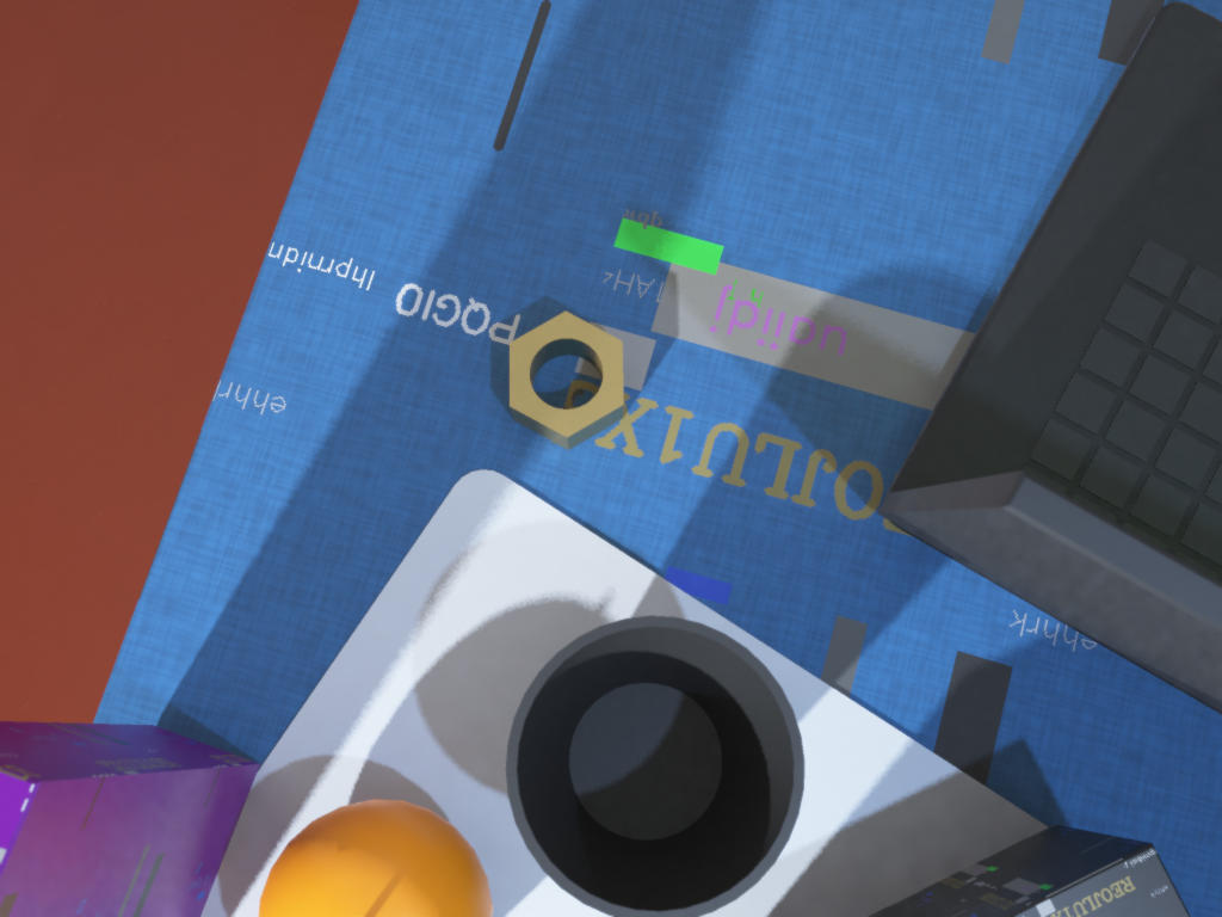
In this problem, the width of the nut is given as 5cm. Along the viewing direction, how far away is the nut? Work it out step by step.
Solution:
True size ≈ 5.0 cm, as given
Endpoints: (510, 380), (622, 380)
Size in pixels = 622 − 510 = 112 px
Focal length ≈ 1310 px
Distance from the camera = focal length × true size ÷ size in pixels = 1310 × 5.0 ÷ 112 = 58.5 cm
